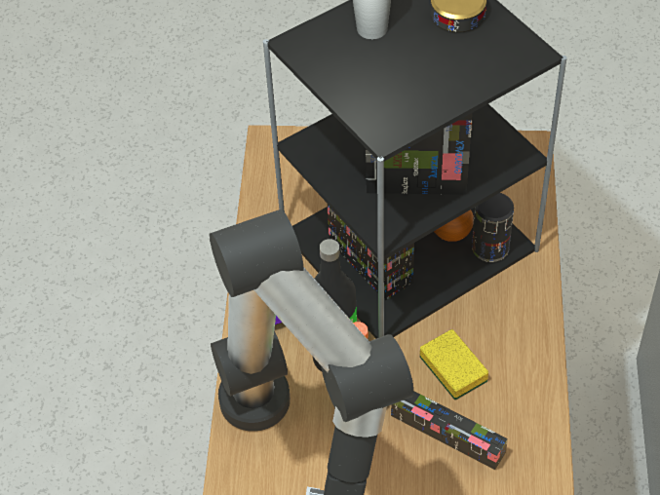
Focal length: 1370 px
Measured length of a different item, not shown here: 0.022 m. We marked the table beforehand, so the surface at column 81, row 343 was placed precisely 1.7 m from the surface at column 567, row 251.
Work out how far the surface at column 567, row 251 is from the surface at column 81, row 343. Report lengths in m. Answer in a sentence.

Going straight from the surface at column 567, row 251 to the surface at column 81, row 343 covers 1.7 m.

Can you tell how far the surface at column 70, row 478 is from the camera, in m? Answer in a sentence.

The camera is separated from the surface at column 70, row 478 by 4.29 m.

